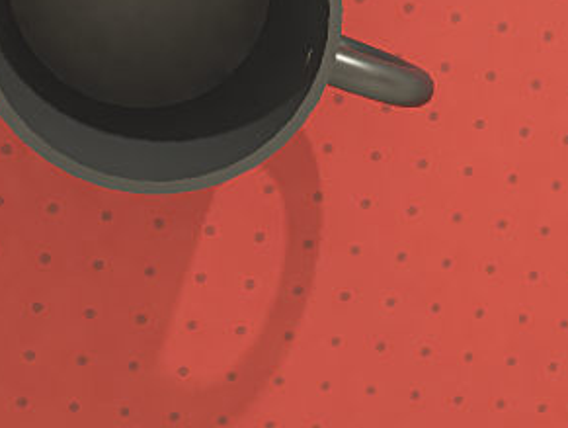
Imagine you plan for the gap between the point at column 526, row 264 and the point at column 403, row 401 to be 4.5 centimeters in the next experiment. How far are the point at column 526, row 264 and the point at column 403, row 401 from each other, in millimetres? 62
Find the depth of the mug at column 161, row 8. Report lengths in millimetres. 325
